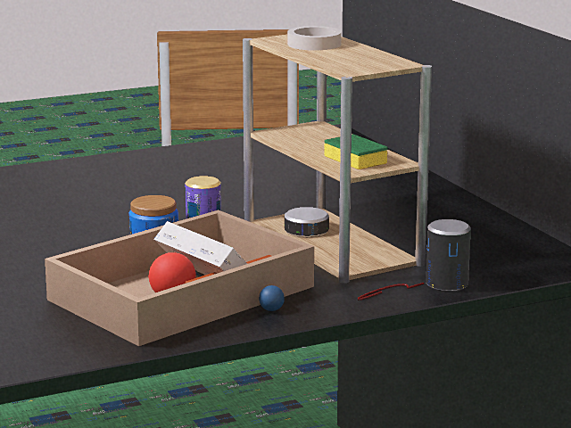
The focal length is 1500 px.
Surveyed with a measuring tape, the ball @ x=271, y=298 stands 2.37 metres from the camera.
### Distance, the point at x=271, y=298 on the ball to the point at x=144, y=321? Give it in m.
about 0.22 metres

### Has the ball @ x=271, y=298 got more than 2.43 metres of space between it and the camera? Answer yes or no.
no

